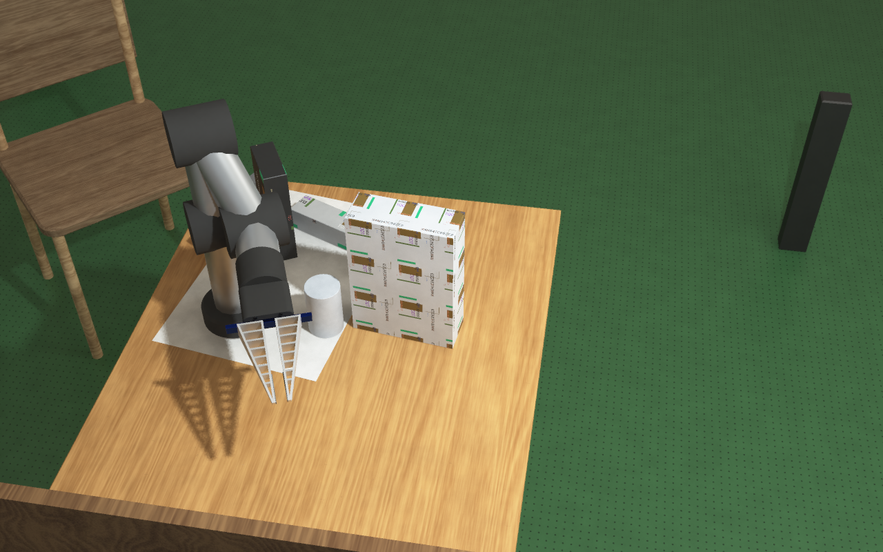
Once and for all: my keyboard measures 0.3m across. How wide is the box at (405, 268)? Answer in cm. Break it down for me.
Depth ~ 155.6 cm
Edges: (347, 259), (463, 281)
Size in the image = sqrt((463 - 347)**2 + (281 - 259)**2) = 118 px
Focal length ~ 1050 px
Real size = depth * size in the image / focal length = 155.6 * 118 / 1050 = 17.5 cm
